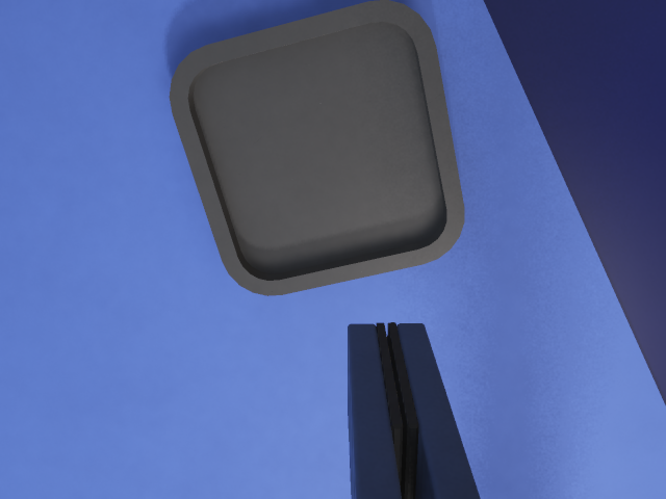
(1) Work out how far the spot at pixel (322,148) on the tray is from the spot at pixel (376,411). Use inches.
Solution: 5.9 inches
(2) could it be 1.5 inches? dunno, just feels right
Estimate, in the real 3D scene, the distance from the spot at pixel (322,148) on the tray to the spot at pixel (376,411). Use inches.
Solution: 5.9 inches
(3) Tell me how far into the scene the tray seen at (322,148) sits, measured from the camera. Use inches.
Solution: 8.7 inches
